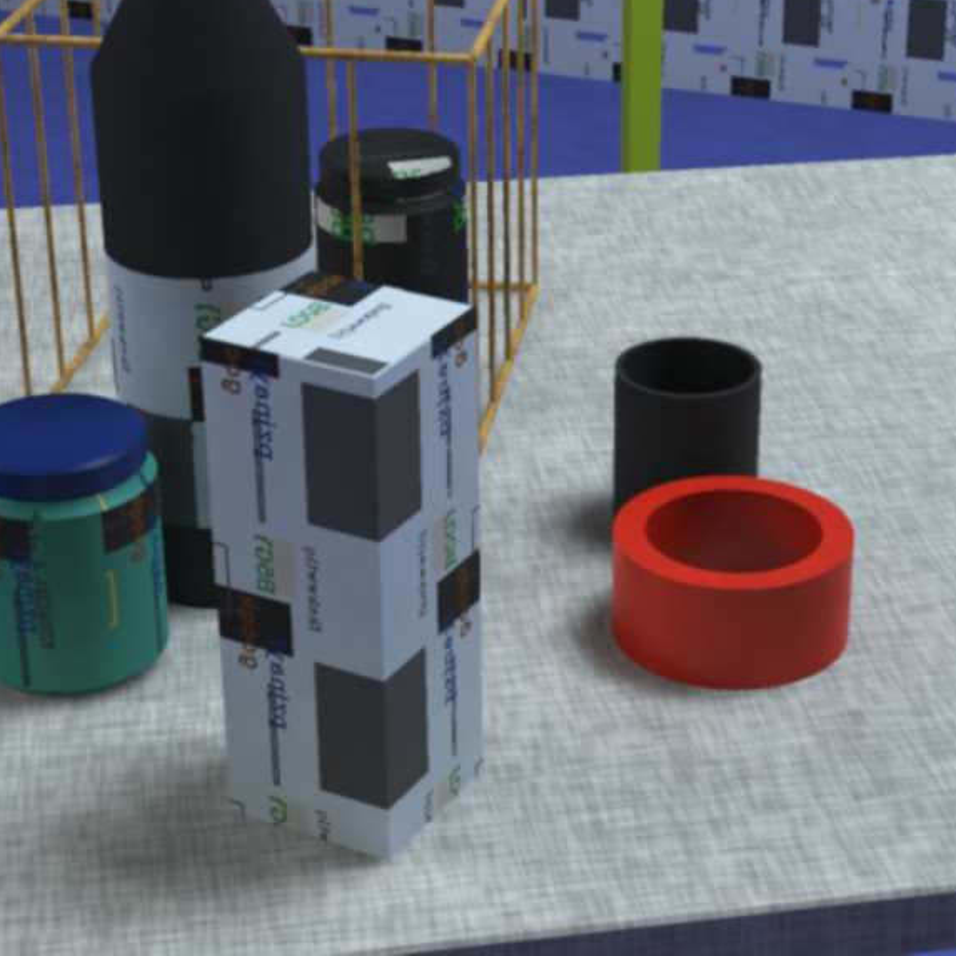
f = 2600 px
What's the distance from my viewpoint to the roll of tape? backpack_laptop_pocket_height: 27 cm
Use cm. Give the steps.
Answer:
True size ≈ 10.0 cm
Endpoints: (613, 583), (851, 583)
Size in the image = 851 − 613 = 238 px
Depth = focal length × true size ÷ size in the image = 2600 × 10.0 ÷ 238 = 109.2 cm
